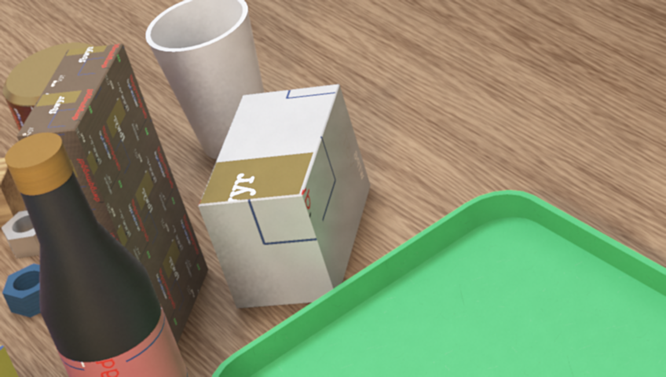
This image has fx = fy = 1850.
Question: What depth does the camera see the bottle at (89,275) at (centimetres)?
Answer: 95 cm

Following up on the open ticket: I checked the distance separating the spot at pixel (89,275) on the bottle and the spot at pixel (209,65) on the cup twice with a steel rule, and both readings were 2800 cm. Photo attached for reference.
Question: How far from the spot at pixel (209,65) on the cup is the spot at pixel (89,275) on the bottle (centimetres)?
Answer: I think there's been a mix-up: it looks like 33.8 cm, not 2800 cm.

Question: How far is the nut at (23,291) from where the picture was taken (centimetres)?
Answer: 121.7 cm

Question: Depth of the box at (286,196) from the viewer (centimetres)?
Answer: 110.7 cm

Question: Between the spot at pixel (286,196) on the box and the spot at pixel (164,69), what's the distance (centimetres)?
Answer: 21.2 cm

